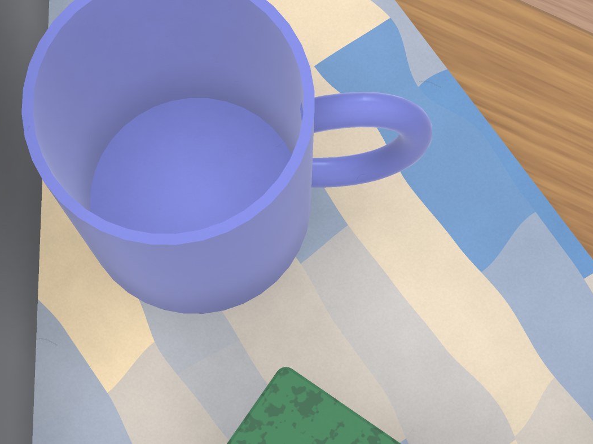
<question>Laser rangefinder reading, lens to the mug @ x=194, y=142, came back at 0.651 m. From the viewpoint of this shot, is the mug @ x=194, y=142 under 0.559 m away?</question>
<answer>No</answer>
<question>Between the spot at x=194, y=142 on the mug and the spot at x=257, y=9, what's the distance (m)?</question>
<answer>0.144 m</answer>
